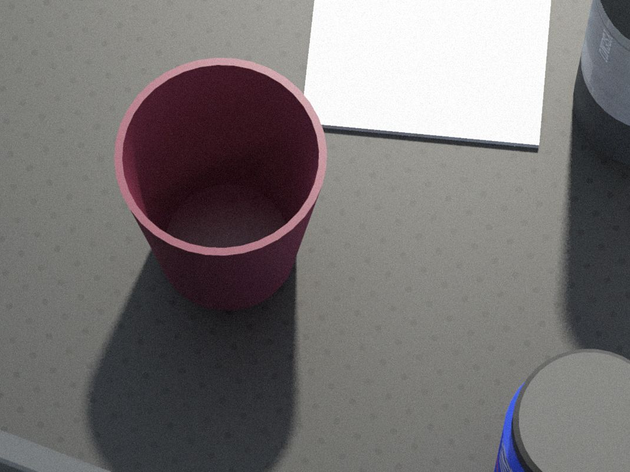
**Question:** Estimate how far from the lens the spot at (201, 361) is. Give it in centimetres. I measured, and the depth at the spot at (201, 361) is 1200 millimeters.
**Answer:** 120 cm

